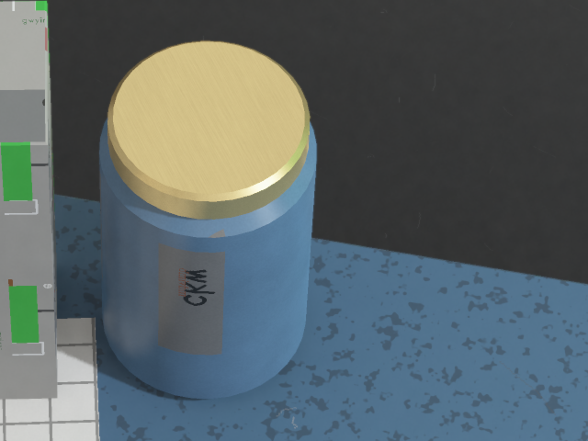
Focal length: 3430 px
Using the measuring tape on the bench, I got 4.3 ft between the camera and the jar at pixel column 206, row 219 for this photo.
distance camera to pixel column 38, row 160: 4.2 ft
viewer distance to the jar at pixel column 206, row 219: 4.3 ft
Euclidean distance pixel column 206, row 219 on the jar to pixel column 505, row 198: 1.8 ft
